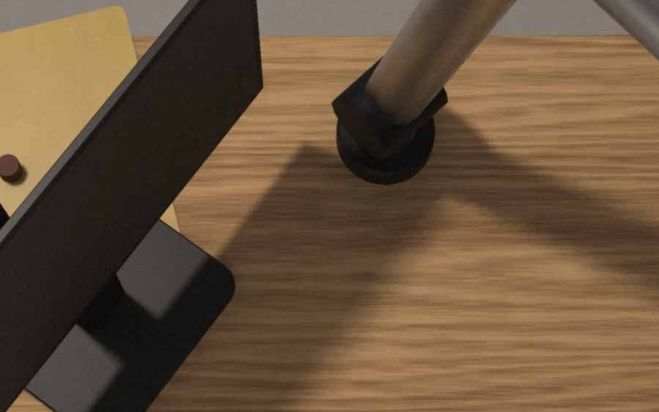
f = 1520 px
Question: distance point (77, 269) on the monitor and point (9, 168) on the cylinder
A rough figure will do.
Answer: 1ft

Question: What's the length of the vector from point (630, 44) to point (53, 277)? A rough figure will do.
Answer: 2ft

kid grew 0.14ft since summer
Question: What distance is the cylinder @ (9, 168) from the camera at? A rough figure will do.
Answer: 5ft

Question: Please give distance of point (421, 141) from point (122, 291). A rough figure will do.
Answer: 1ft

